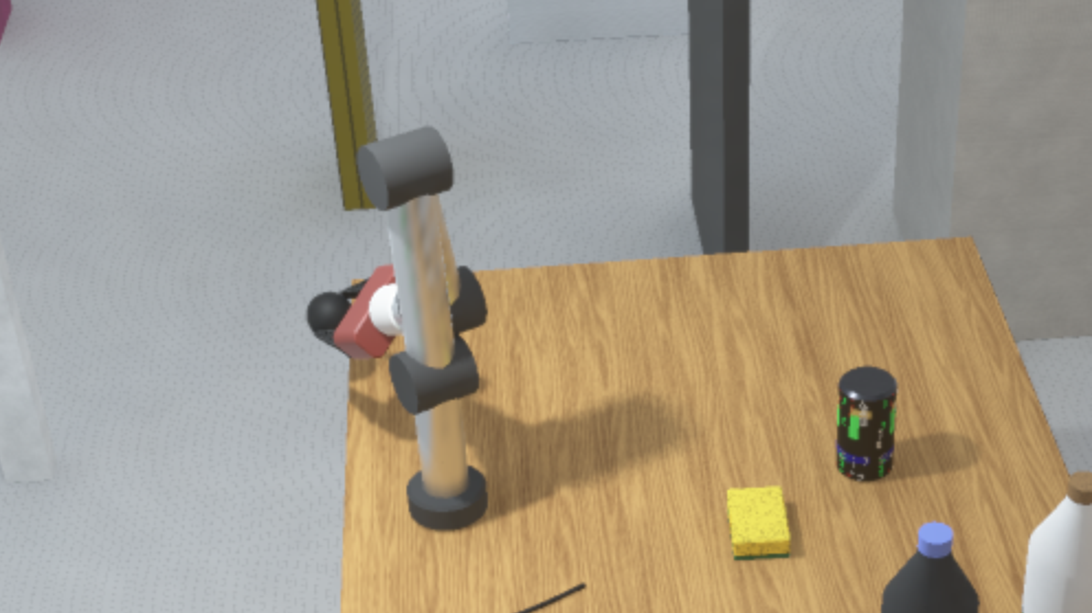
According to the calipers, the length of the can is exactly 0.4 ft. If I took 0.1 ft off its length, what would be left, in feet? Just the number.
0.3
